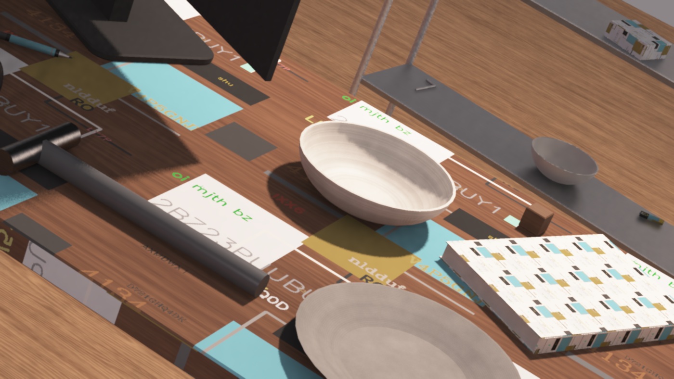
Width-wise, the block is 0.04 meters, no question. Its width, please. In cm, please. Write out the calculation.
Physical size ≈ 4.0 cm, as given
There's nothing to calculate: the width is 4.0 cm.
